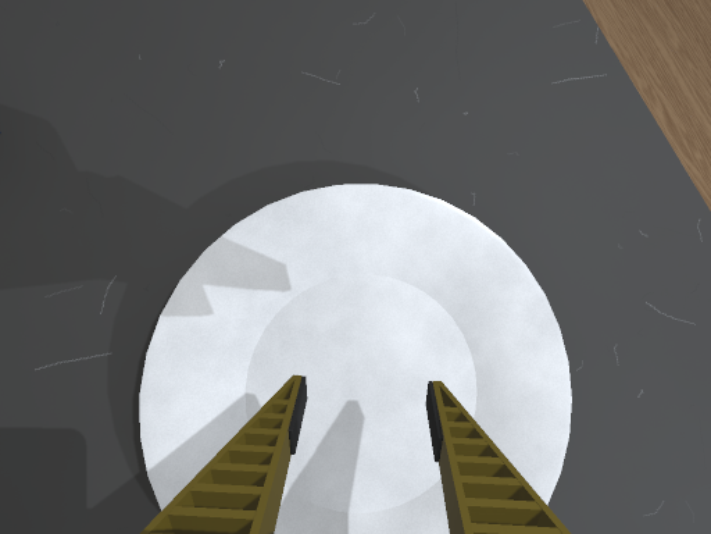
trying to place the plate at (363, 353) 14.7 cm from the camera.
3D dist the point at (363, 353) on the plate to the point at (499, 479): 9.7 cm
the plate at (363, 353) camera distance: 19.5 cm
